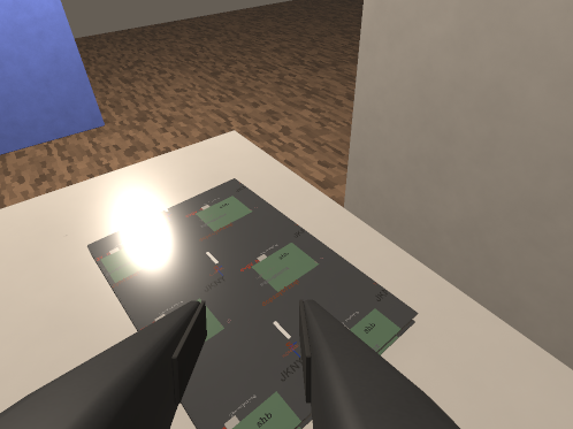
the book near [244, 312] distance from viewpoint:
0.282 m
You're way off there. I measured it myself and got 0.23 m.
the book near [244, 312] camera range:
0.23 m
